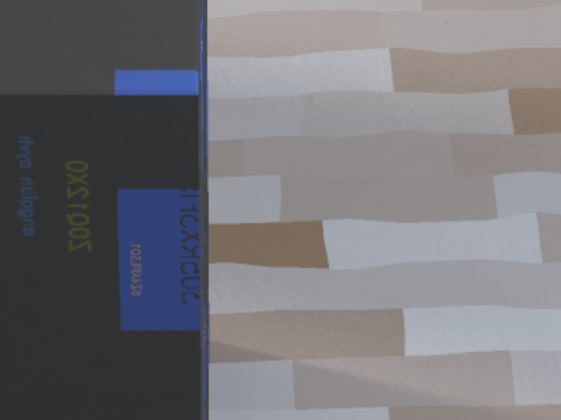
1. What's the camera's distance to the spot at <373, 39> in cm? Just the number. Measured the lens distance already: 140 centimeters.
140
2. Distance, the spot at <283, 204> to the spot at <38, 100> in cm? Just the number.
37.1
